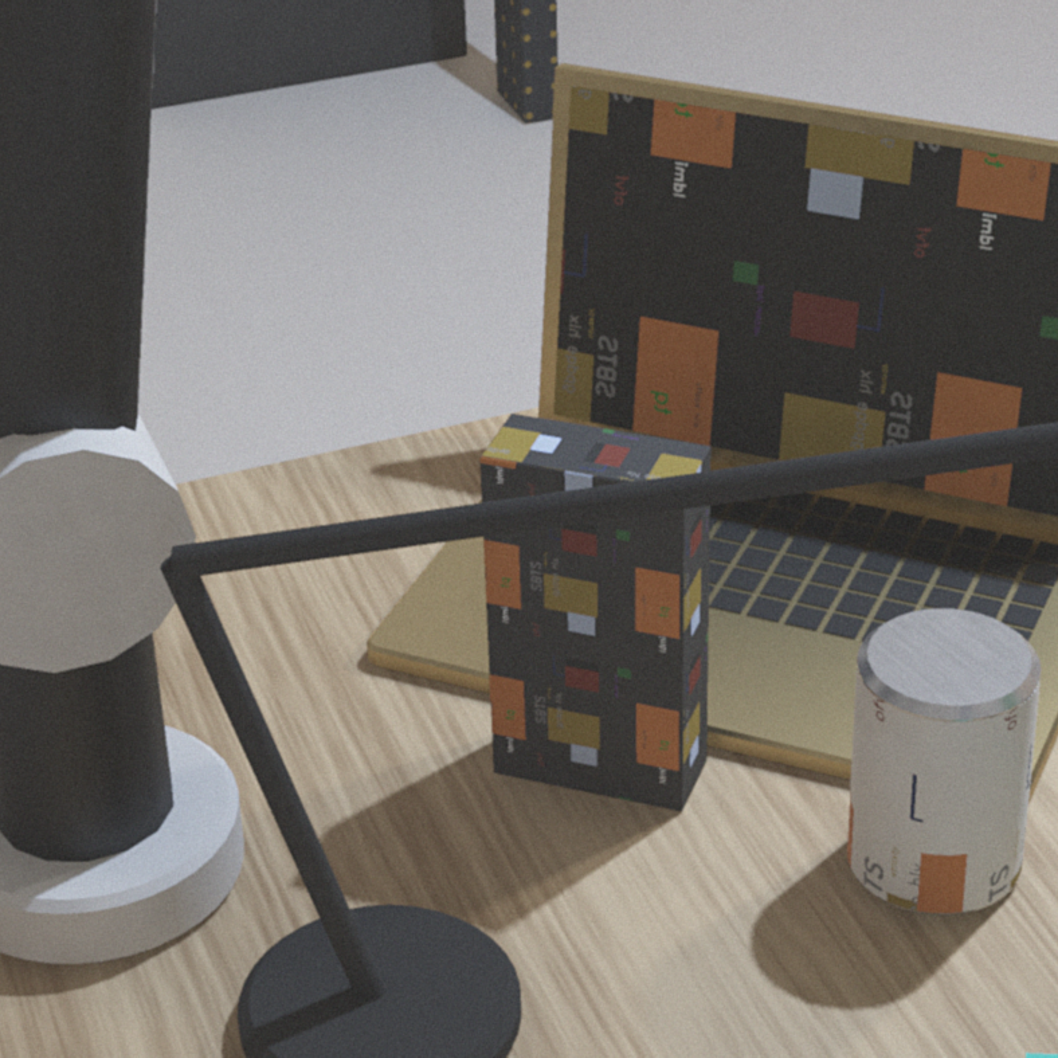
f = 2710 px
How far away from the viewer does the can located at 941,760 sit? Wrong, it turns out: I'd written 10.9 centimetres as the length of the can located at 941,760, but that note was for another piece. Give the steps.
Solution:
Physical span ≈ 12.7 cm
Endpoints: (932, 915), (952, 609)
Span in the image = √((952 - 932)² + (915 - 609)²) = 307 px
Depth = focal length · physical span / span in the image = 2710 · 12.7 / 307 = 112.1 cm
